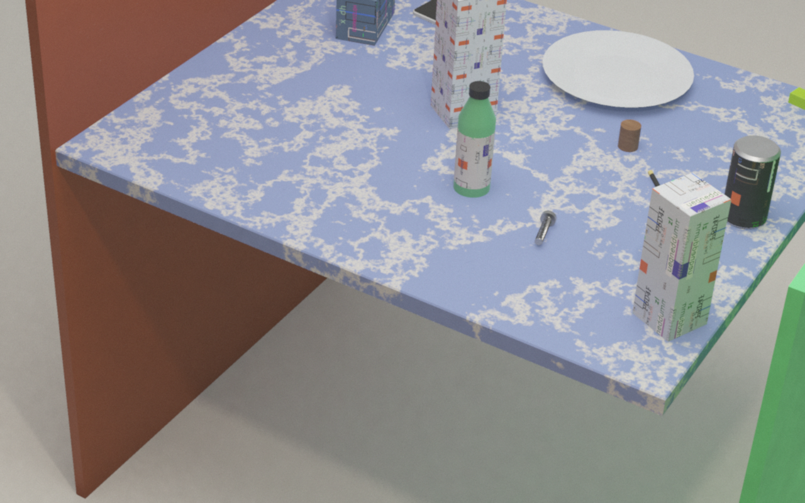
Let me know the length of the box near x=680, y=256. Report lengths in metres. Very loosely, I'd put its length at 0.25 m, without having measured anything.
Estimated 0.22 m.
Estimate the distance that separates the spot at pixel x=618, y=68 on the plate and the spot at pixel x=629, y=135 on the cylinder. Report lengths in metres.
It comes to 0.24 m.
